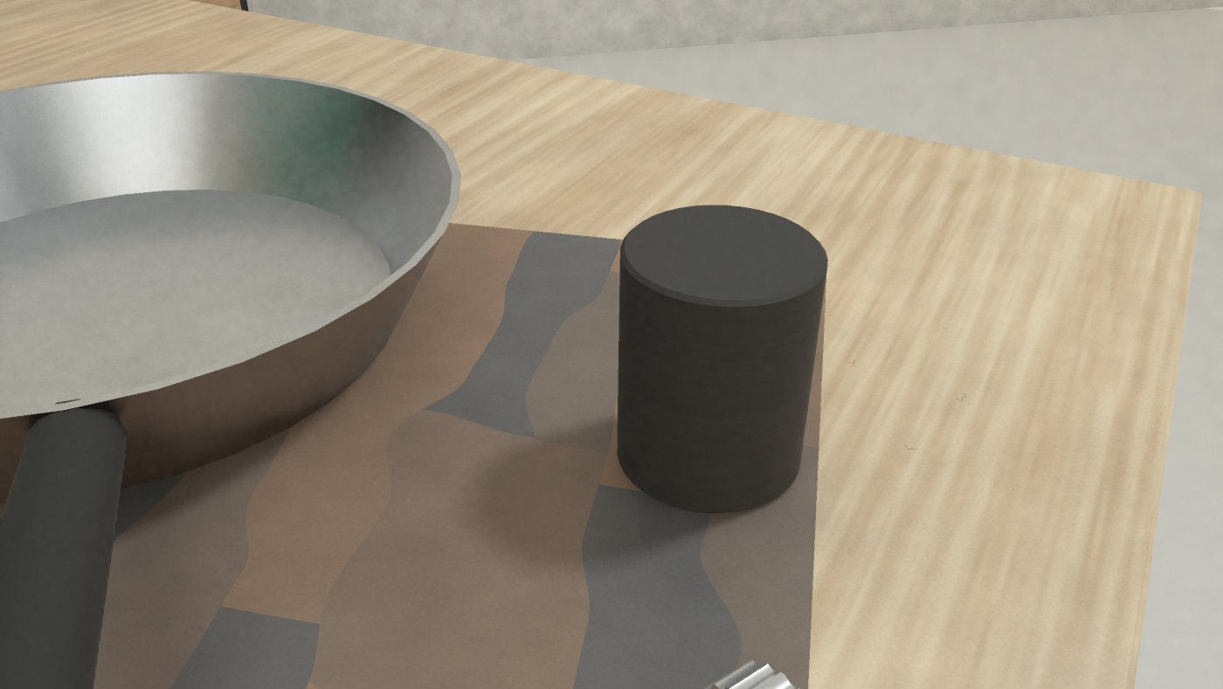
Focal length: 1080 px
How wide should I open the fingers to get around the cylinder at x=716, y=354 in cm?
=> 5 cm
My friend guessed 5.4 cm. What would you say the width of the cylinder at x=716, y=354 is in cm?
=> 5 cm
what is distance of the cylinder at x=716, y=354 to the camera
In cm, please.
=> 26.4 cm
